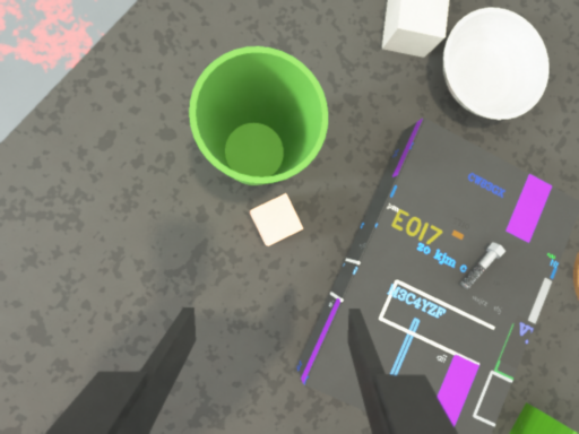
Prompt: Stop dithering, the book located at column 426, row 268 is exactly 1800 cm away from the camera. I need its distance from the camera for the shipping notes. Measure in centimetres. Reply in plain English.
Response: About 25.3 cm, going by the photo. Is 1800 cm a typo?

